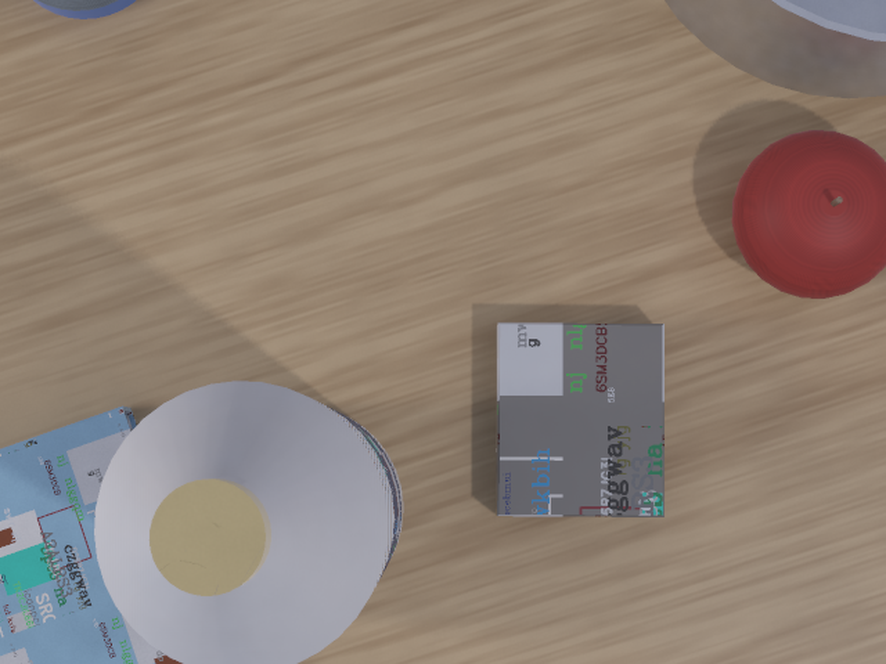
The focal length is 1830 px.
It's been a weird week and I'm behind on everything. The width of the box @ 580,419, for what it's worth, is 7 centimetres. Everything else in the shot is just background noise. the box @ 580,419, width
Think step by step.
Physical size ≈ 7.0 cm (your figure)
No estimate is needed, so the answer is 7.0 cm.
